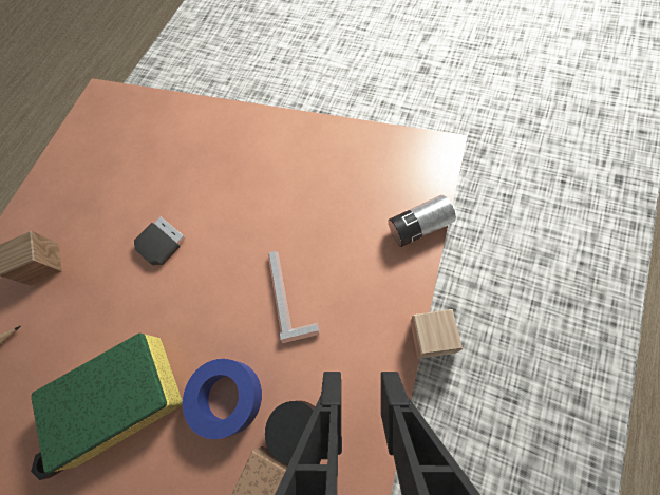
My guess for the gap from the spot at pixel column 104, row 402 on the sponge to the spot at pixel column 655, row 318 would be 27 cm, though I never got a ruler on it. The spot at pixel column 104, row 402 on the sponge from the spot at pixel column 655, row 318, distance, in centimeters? Close to 121.1 cm.
